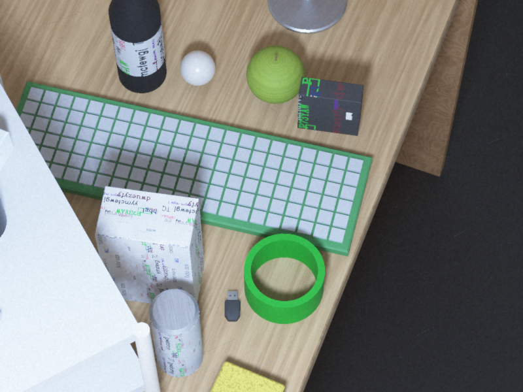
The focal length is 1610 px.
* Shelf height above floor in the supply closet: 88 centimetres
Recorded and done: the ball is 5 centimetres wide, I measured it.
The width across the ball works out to 5 centimetres.
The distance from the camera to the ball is 236 centimetres.
